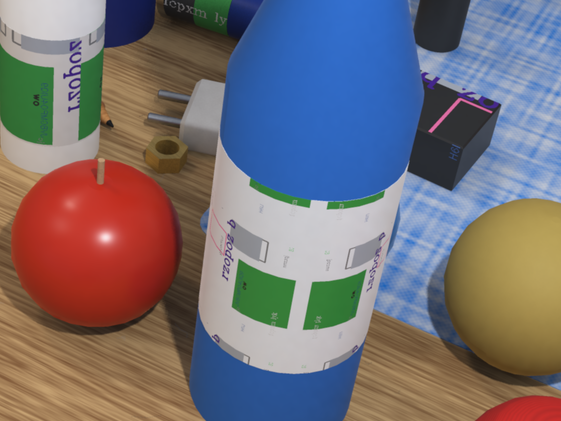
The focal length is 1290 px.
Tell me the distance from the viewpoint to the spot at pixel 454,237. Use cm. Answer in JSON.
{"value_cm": 55.6}

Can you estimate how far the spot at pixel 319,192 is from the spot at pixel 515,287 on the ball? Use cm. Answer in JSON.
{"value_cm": 11}

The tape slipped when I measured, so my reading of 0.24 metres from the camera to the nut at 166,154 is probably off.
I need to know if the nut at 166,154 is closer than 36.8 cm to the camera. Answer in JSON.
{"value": false}

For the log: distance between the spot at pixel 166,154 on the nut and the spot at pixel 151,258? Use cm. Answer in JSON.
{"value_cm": 10.9}

